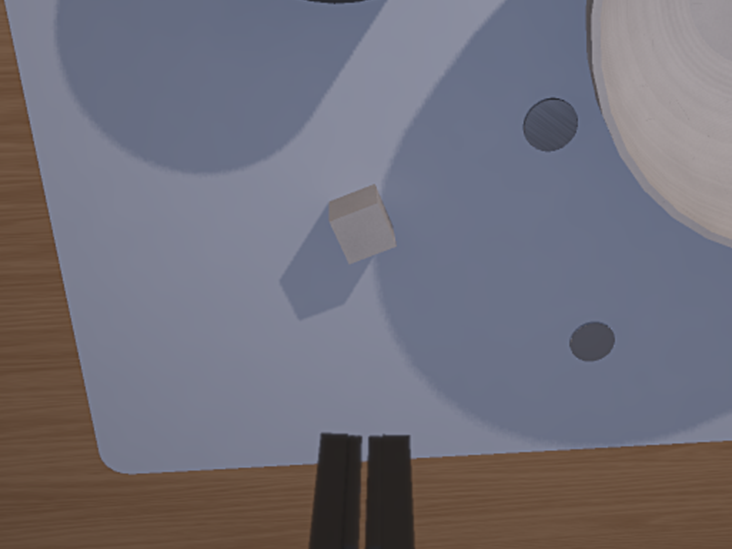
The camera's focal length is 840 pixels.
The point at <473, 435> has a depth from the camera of 433 millimeters.
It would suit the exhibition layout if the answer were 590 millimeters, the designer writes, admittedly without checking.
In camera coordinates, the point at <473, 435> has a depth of 433 millimeters.
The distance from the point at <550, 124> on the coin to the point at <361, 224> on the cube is 91 millimeters.
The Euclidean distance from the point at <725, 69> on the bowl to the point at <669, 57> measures 26 millimeters.
